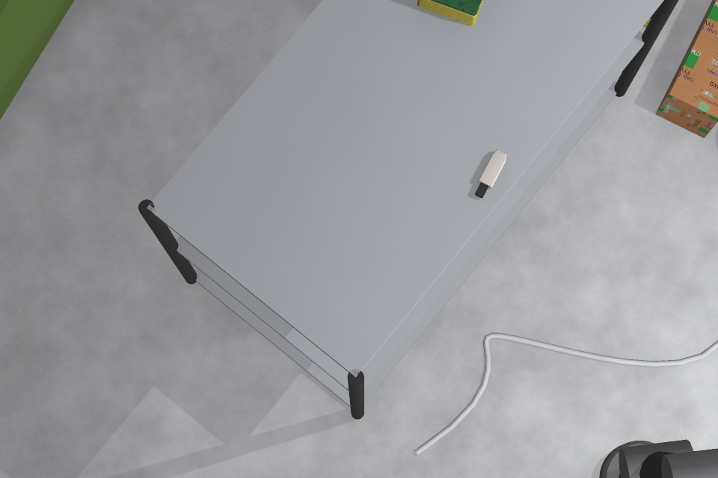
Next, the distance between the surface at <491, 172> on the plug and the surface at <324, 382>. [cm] 47cm.
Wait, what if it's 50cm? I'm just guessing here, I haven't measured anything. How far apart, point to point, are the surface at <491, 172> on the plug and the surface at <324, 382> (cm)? 47cm.
